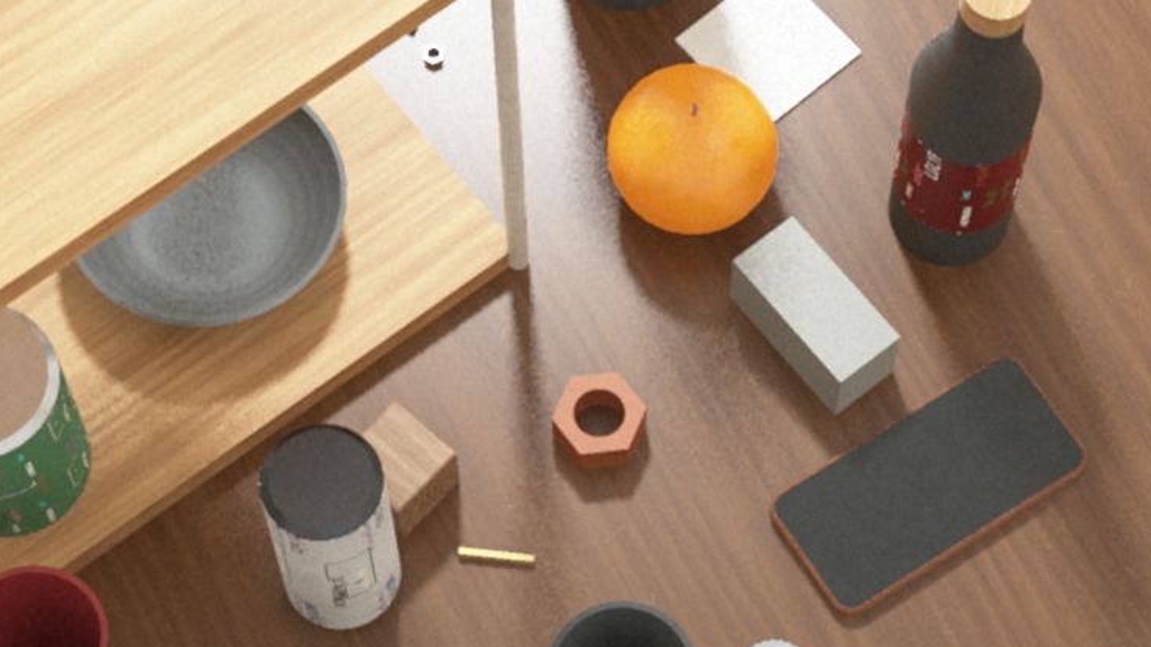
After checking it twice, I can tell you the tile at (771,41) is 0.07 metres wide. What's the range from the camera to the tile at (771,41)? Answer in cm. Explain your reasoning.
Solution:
Real size ≈ 7.0 cm (your figure)
Opposite edges: (723, 1), (812, 90)
Size in pixels = √((812 - 723)² + (90 - 1)²) = 126 px
Focal length ≈ 3470 px
Distance = focal length · real size / size in pixels = 3470 · 7.0 / 126 = 192.8 cm
